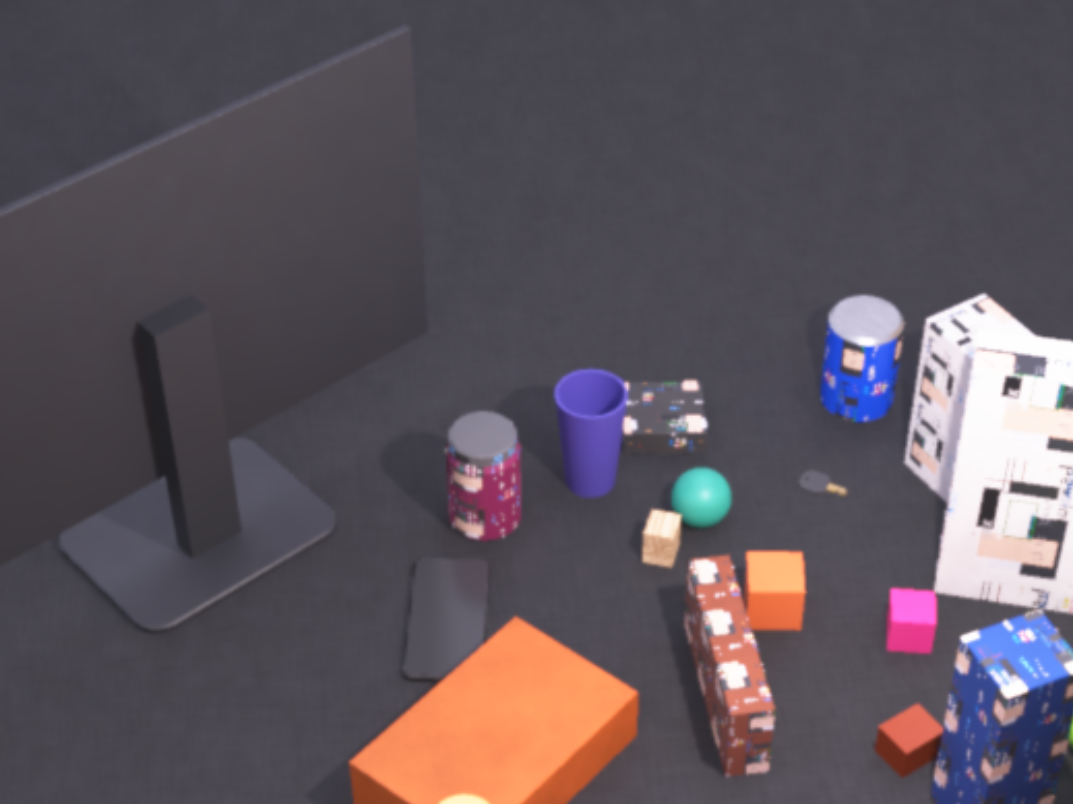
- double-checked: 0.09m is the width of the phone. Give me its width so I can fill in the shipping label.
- 0.09m
